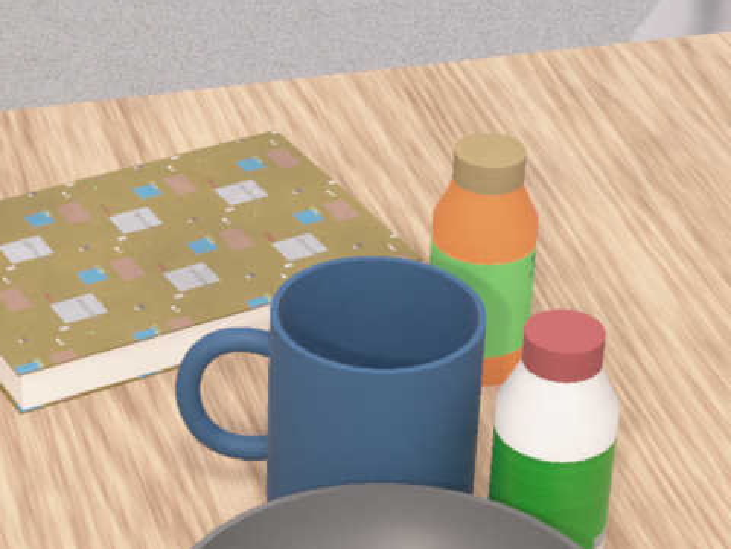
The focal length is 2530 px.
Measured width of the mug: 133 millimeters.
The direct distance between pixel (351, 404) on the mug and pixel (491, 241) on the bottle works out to 148 millimeters.
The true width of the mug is 133 millimeters.
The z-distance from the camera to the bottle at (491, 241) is 1159 millimeters.
